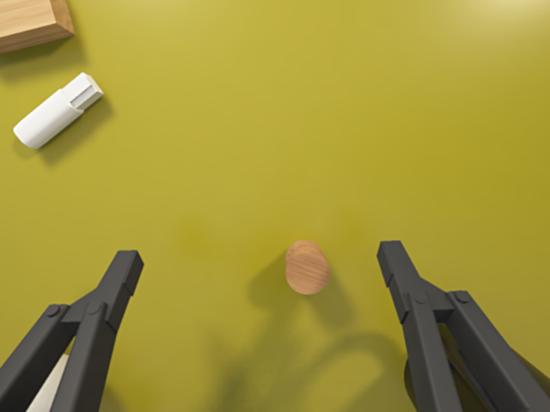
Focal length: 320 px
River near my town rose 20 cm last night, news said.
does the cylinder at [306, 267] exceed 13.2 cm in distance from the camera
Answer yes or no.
Yes
